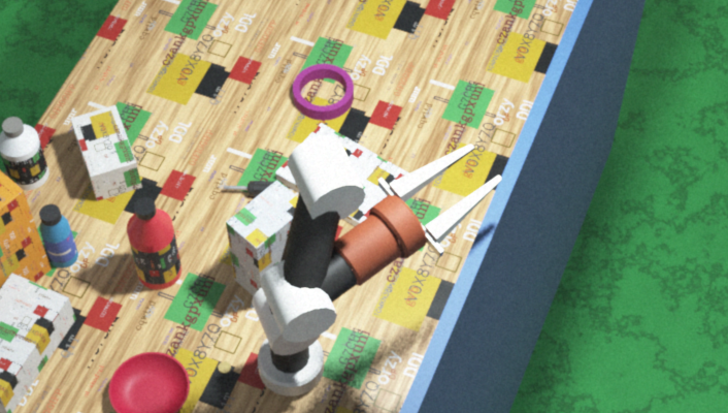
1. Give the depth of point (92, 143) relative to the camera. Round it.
~2.2m.
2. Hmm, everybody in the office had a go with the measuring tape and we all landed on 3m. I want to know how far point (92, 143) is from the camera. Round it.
3m.
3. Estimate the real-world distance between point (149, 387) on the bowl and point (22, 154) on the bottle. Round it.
~0.6m.
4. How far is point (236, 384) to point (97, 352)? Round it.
~0.3m.
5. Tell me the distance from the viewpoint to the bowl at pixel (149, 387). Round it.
~2.8m.
